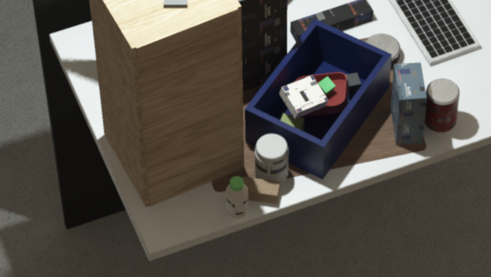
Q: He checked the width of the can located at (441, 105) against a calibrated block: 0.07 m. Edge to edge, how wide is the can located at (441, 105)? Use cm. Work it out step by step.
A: Real size = 7.0 cm, as given
No estimate is needed, so the answer is 7.0 cm.
